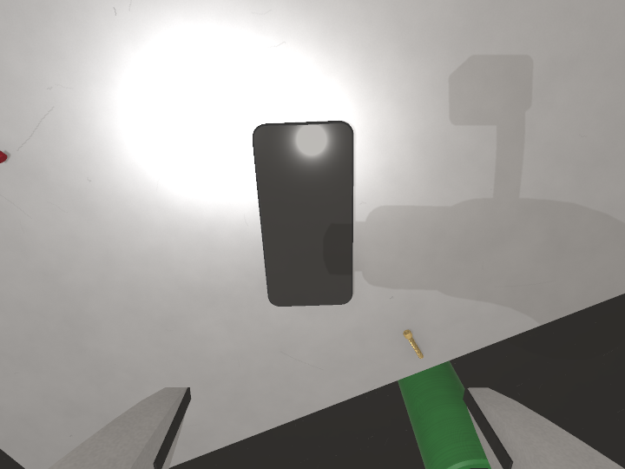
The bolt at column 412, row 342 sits 31 cm from the camera.
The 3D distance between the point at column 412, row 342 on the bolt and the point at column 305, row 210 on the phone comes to 17 cm.
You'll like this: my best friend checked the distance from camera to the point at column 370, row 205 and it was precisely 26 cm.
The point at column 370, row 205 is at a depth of 26 cm.
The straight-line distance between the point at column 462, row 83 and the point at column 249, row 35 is 15 cm.
